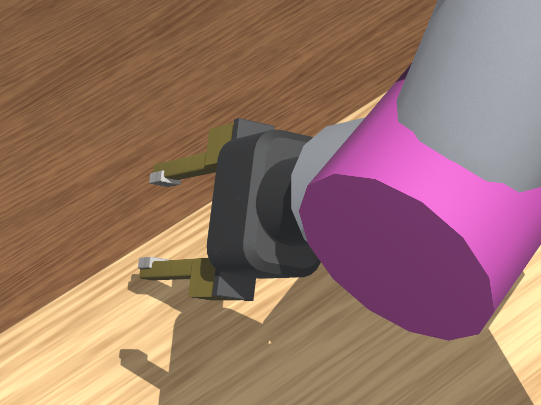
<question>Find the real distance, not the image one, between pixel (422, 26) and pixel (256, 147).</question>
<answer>~154.9 cm.</answer>
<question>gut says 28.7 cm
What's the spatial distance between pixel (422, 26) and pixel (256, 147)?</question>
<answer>~154.9 cm.</answer>
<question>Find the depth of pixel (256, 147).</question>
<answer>~58.6 cm.</answer>
